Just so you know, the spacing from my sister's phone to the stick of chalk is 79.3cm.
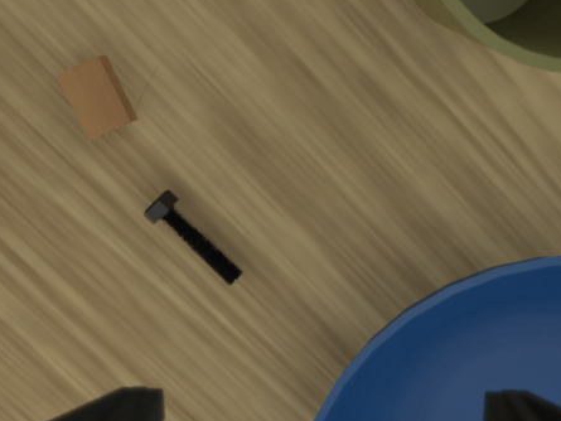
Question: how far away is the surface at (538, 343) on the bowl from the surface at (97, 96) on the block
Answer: 19.5cm

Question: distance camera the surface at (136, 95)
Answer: 23.6cm

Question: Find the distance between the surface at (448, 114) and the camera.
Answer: 23.1cm

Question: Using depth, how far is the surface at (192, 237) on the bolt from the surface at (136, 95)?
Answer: 5.8cm

